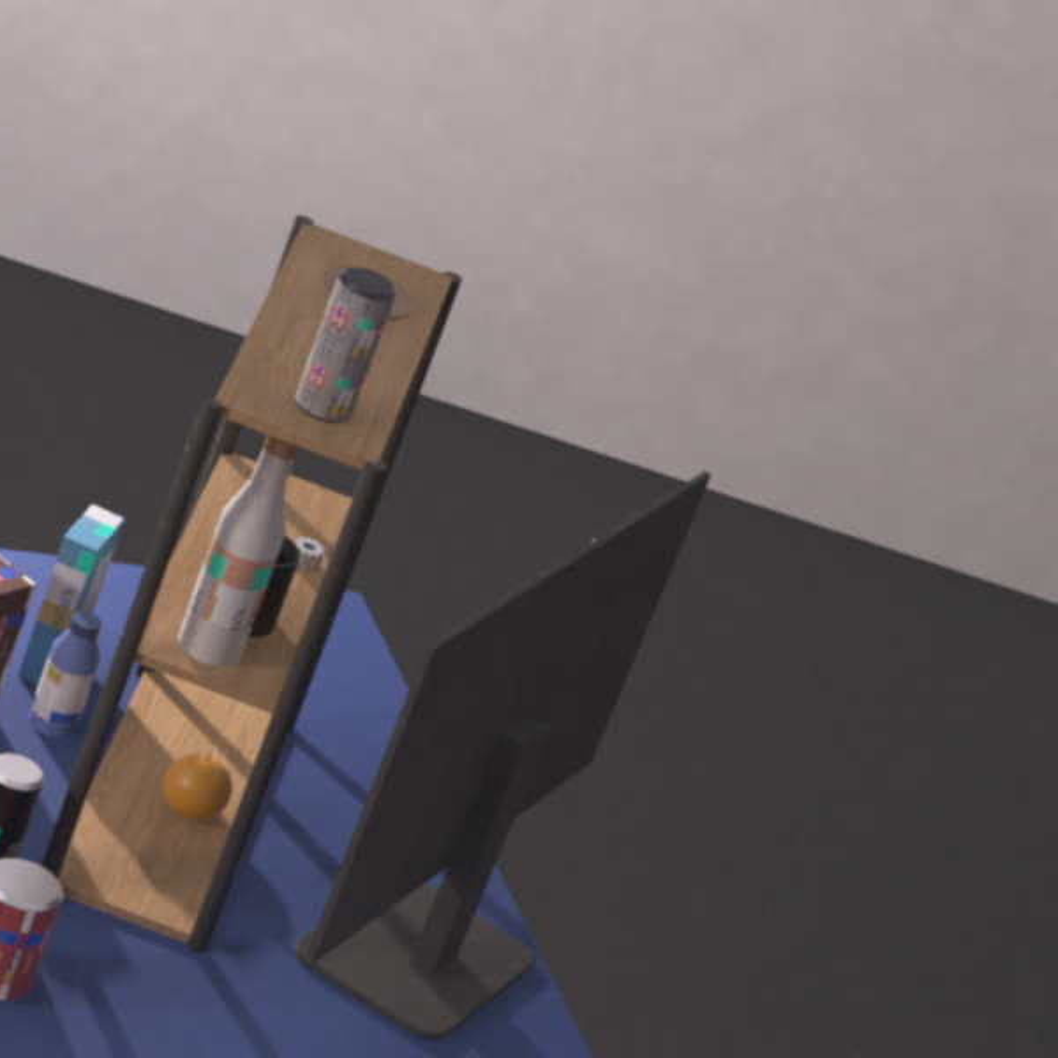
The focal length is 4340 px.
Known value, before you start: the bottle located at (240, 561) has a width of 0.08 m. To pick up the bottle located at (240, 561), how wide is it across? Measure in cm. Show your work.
Real span ~ 8.0 cm (given)
There's nothing to calculate: the width is 8.0 cm.
